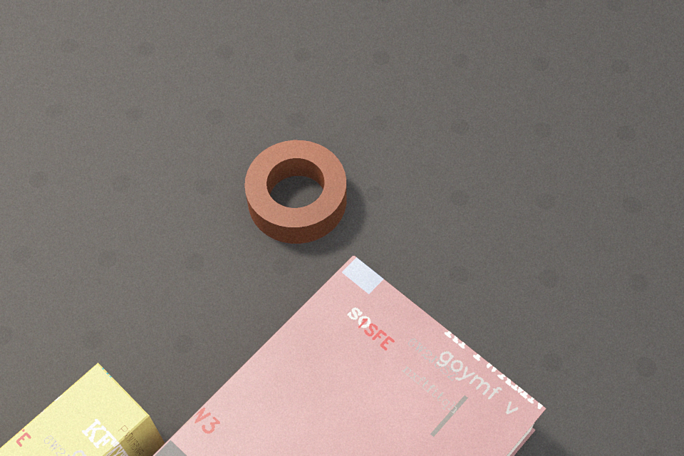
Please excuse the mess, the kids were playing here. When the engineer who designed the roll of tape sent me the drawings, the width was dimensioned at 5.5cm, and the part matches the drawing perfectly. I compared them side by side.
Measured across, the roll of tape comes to 5.5cm.
